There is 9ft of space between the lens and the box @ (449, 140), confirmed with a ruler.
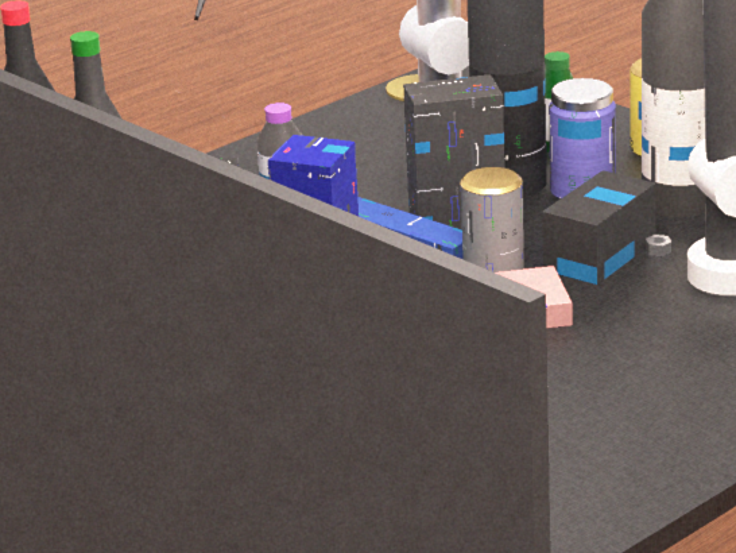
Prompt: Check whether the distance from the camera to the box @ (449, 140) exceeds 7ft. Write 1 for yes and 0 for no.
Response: 1

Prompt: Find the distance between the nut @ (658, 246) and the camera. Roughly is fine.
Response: 9ft

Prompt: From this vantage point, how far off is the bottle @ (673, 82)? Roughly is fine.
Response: 9ft

